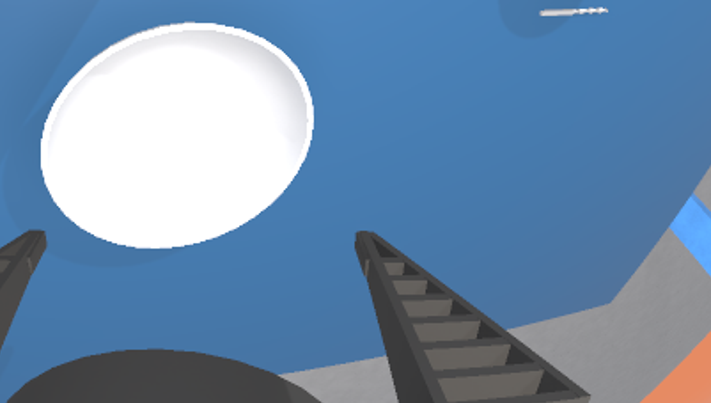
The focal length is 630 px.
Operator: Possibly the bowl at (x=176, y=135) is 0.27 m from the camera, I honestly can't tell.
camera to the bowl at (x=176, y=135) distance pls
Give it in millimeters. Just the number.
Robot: 333
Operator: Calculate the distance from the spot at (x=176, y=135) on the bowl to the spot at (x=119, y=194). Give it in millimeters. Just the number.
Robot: 46
